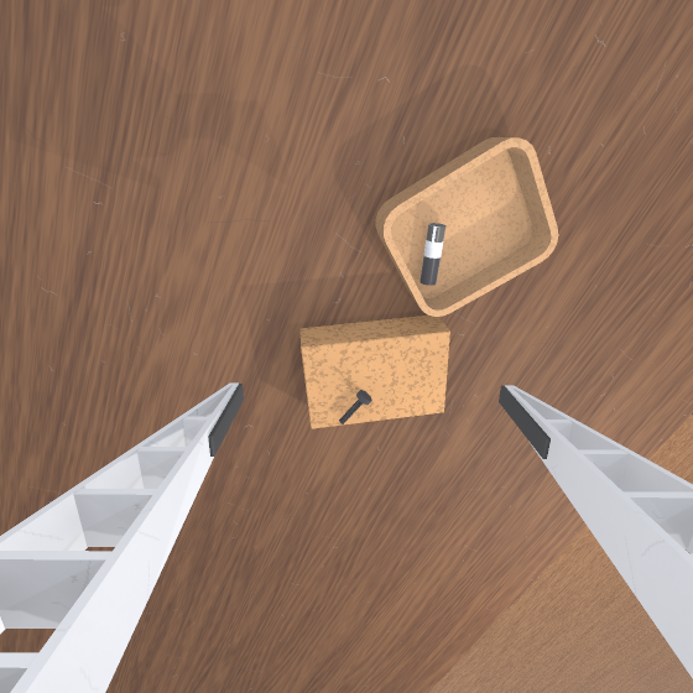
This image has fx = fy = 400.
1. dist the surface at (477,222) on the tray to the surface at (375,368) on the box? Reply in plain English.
Around 5.9 in, point to point.
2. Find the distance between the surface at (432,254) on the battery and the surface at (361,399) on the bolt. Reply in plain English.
Around 5.4 in, point to point.
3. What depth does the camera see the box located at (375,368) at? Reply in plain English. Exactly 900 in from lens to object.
That 900 in doesn't fit this picture. I'd estimate 14 in.
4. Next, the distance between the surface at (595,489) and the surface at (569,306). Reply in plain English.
14.2 in
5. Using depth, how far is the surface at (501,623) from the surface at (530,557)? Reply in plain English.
It comes to 78.1 in.
